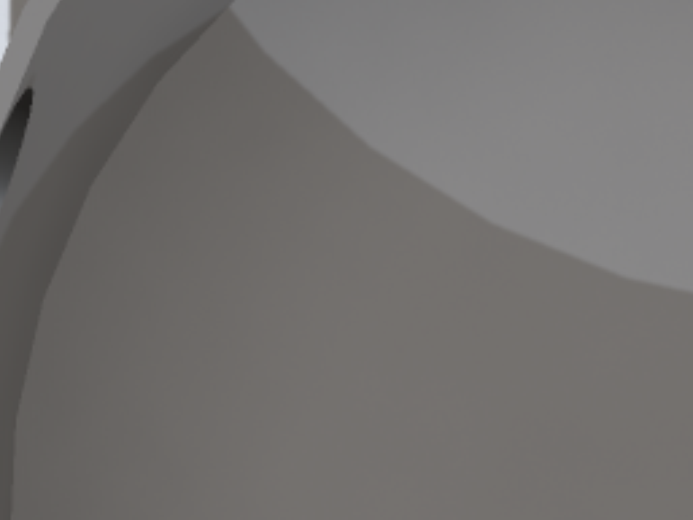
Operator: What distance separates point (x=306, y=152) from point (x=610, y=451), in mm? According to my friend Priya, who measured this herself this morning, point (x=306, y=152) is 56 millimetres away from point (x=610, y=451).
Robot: 56
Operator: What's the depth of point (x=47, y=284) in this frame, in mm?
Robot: 745
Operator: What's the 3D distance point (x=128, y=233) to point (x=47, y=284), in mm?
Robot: 13
